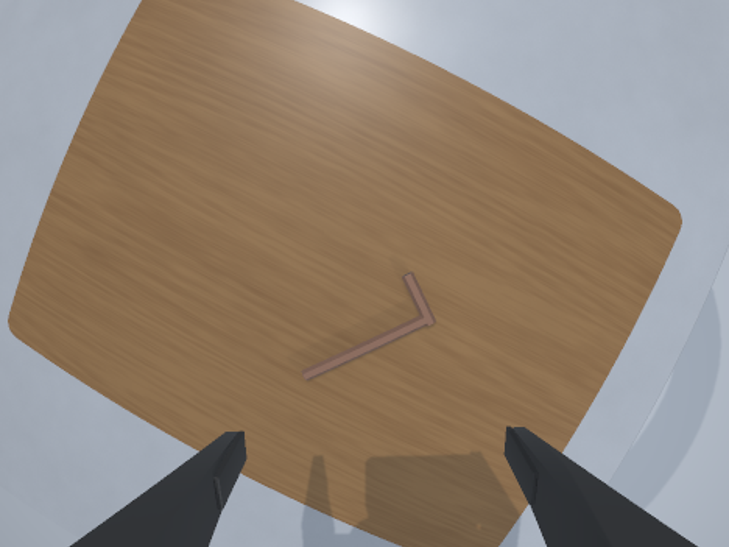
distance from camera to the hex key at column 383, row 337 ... 0.289 m
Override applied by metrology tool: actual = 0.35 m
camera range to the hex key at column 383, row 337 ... 0.35 m
